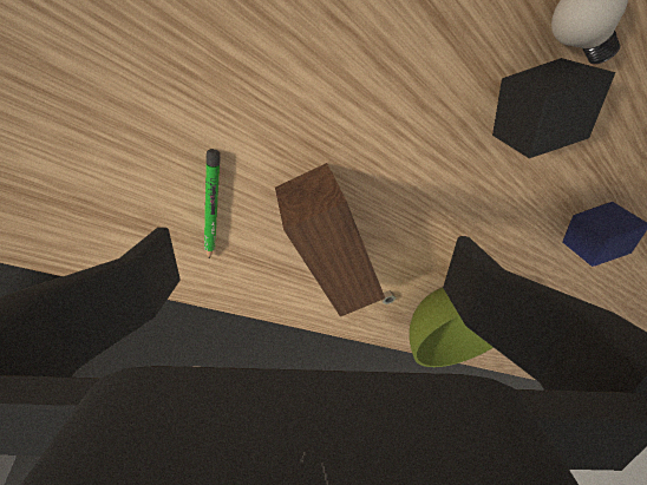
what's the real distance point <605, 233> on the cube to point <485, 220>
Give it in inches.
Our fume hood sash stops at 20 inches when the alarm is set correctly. I'd say 4 inches.
